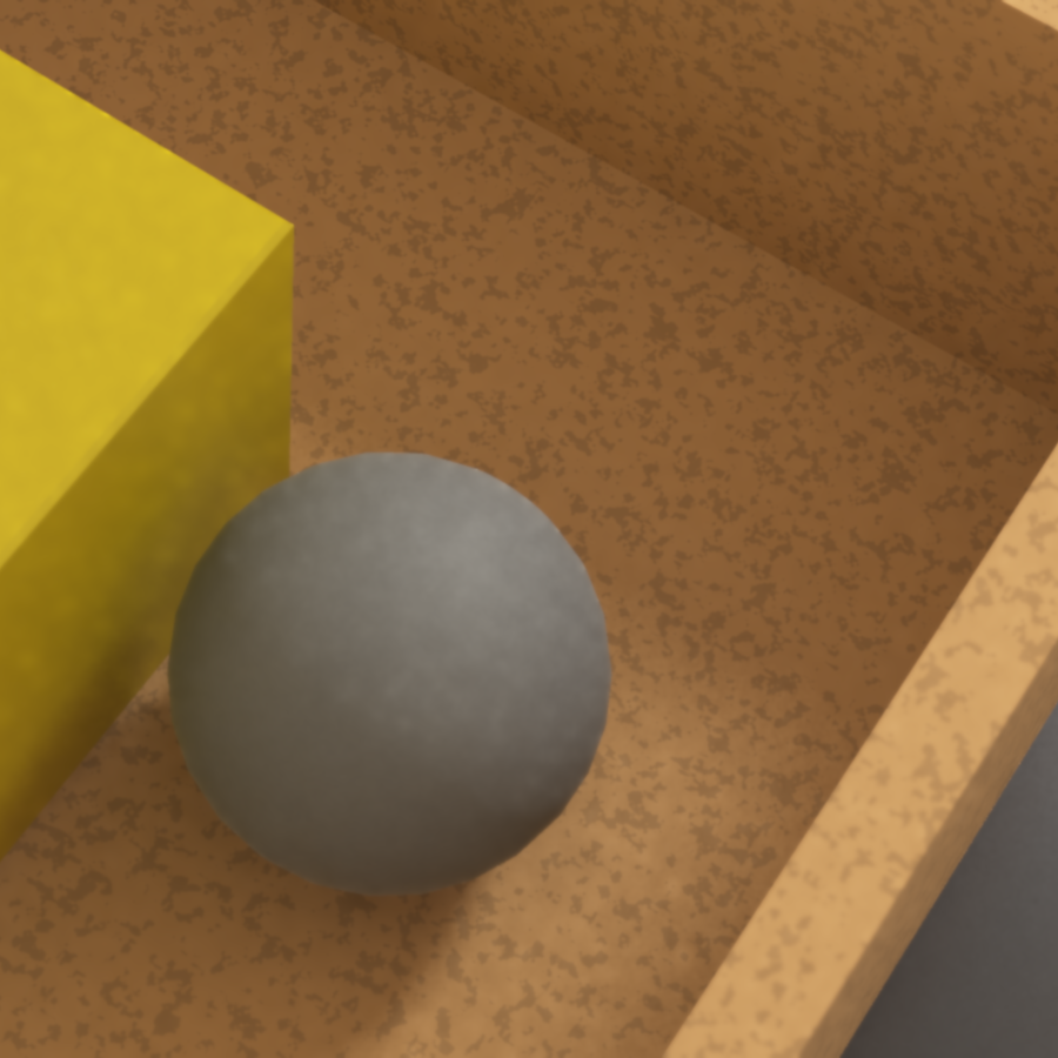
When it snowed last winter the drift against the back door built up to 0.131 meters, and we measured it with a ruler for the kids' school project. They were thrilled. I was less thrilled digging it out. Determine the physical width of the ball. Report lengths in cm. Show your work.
Depth ≈ 38.4 cm
Edge pixels: (167, 674), (610, 674)
Size in pixels = 610 - 167 = 443 px
Focal length ≈ 3290 px
Actual size = depth * size in pixels / focal length = 38.4 * 443 / 3290 = 5.2 cm
